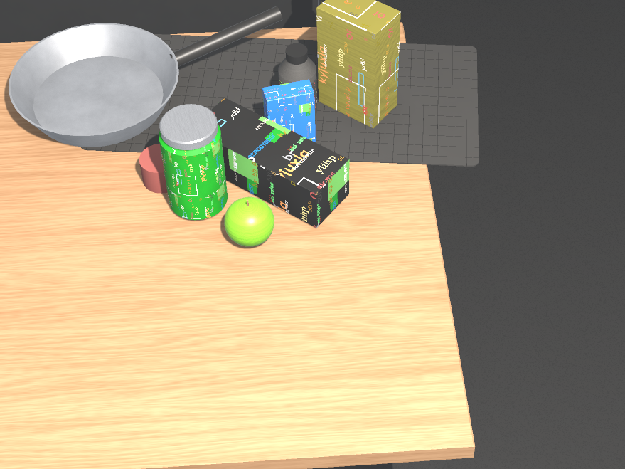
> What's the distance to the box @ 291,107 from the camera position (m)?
1.63 m.
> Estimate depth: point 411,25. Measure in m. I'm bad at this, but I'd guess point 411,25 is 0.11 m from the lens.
3.12 m.
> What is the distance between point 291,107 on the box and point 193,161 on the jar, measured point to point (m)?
0.19 m.
